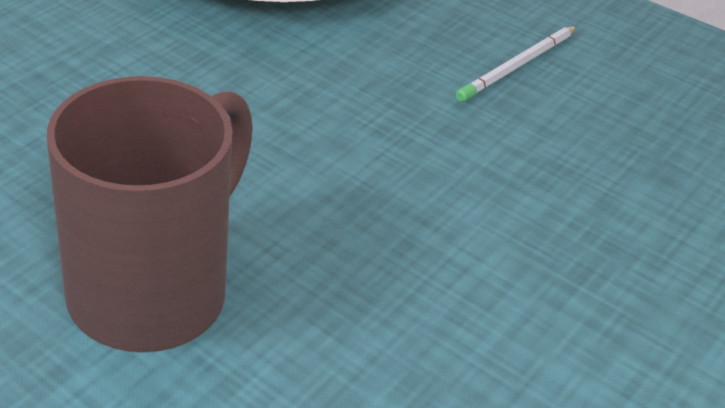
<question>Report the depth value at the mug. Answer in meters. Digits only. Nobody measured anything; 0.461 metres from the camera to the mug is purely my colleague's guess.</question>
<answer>0.401</answer>
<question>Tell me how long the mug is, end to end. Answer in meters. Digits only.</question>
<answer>0.117</answer>
